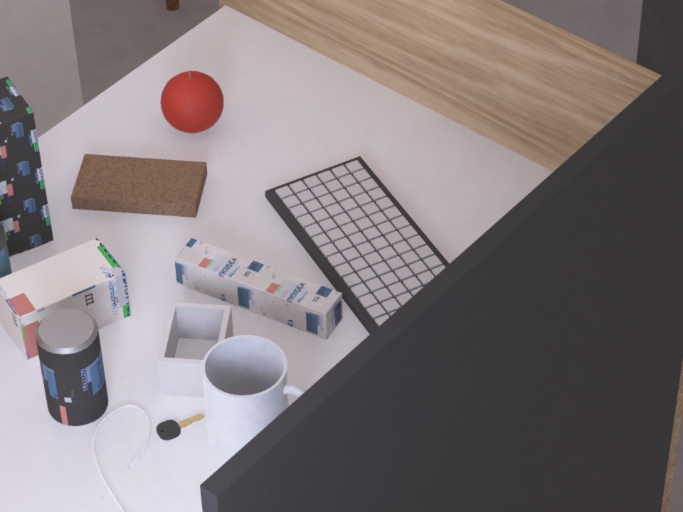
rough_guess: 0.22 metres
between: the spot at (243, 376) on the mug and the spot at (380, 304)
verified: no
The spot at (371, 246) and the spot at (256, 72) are 0.38 metres apart.
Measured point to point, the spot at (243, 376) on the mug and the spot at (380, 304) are 0.21 metres apart.
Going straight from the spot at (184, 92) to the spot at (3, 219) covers 0.29 metres.
